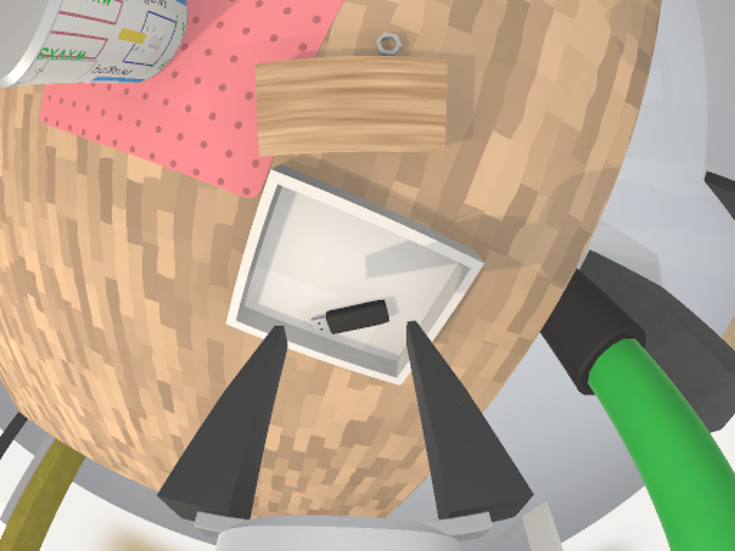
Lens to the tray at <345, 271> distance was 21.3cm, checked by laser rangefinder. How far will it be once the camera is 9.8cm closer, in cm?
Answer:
11.5cm
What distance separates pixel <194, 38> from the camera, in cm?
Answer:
14.1cm
